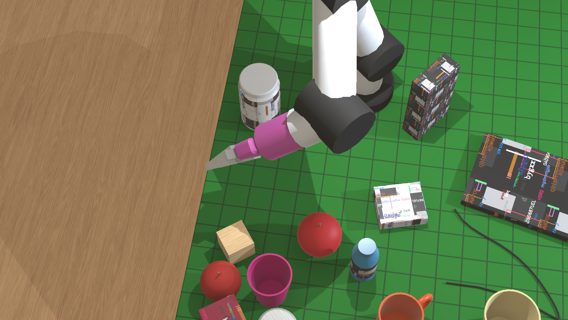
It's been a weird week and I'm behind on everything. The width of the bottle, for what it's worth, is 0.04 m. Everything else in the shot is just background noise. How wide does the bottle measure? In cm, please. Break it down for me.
True size: about 4.0 cm, as given
There's nothing to calculate: the width is 4.0 cm.
